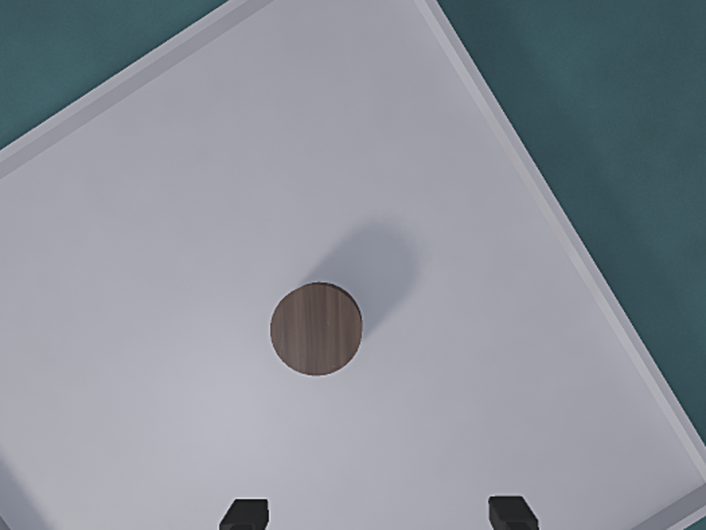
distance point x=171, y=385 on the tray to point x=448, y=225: 0.147 m
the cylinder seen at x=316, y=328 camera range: 0.227 m
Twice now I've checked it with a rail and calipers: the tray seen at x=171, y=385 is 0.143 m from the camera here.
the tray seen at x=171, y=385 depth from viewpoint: 0.143 m
